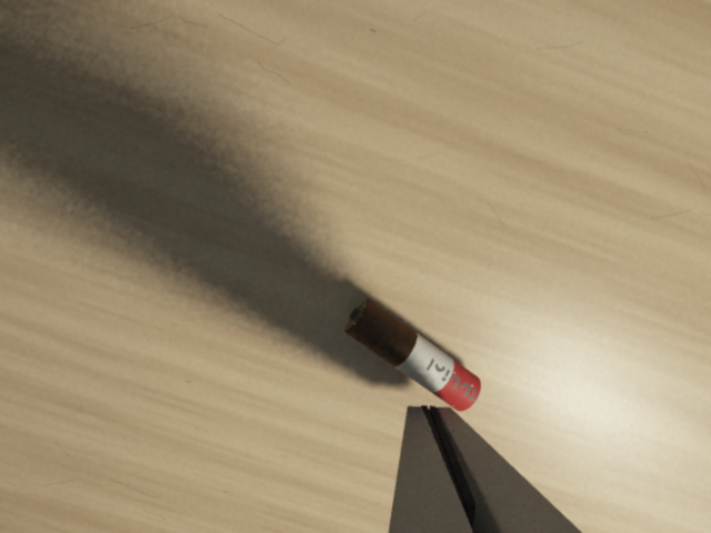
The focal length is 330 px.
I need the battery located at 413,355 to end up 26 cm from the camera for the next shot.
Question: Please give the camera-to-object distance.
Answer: 10.8 cm

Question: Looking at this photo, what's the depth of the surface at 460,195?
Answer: 11.2 cm

